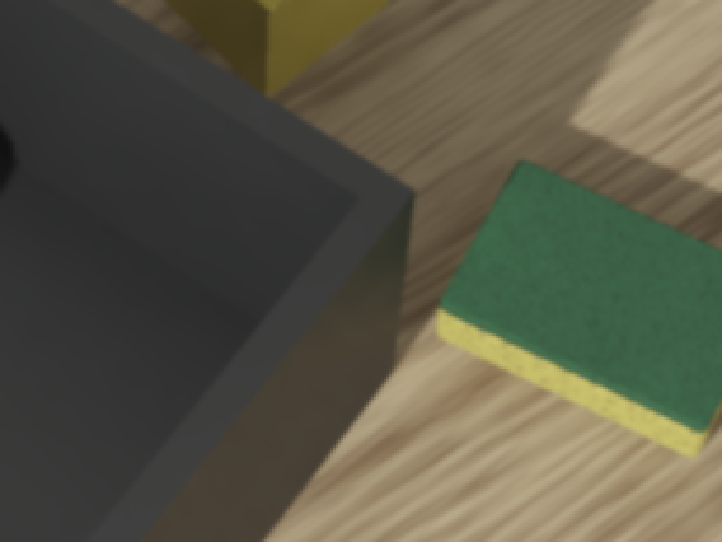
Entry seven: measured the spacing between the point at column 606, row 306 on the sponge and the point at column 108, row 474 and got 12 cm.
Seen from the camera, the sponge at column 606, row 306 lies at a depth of 70.3 cm.
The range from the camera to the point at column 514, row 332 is 69.9 cm.
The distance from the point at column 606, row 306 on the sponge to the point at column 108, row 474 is 12 cm.
